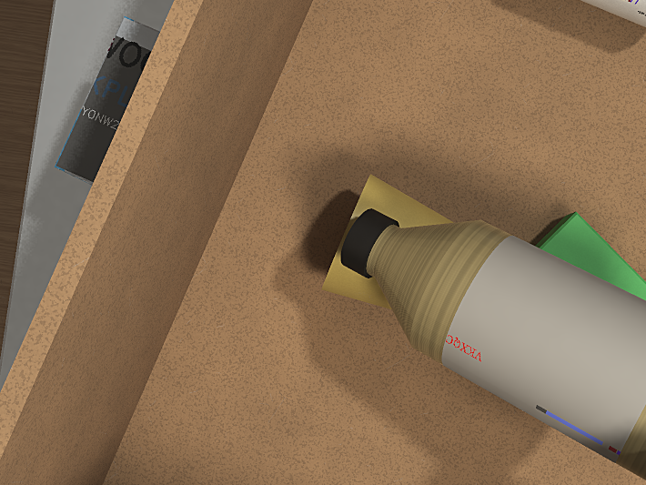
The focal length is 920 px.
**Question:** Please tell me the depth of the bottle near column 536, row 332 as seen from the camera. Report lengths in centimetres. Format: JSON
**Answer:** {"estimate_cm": 36.7}

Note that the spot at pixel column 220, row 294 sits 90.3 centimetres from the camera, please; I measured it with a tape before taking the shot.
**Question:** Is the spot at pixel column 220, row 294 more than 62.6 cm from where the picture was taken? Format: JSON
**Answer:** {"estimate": true}

